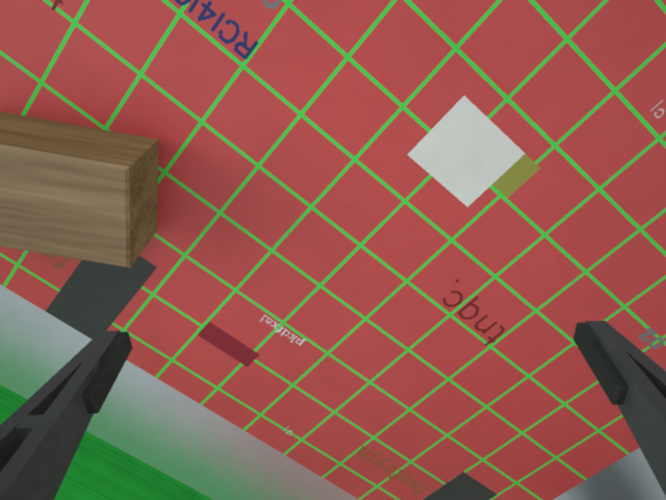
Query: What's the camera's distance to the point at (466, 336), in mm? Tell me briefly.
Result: Looks like 328 millimetres.
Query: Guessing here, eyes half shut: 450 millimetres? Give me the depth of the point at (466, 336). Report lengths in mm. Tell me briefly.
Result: It's roughly 328 millimetres from the lens.
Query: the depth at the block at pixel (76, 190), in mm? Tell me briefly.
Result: Close to 243 millimetres.
